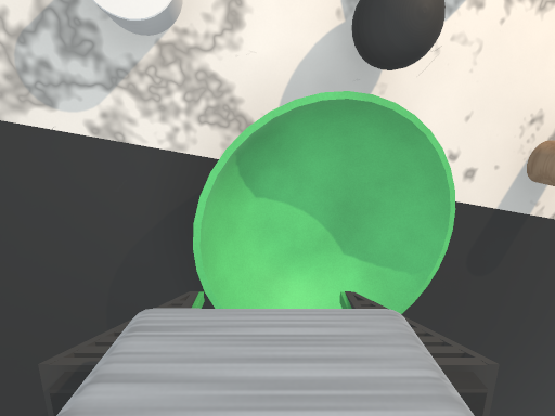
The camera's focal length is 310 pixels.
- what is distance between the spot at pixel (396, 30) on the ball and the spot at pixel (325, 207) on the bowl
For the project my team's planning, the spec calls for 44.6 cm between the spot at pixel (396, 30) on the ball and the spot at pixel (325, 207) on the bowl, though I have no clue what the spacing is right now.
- Roughly 9.3 cm in a straight line.
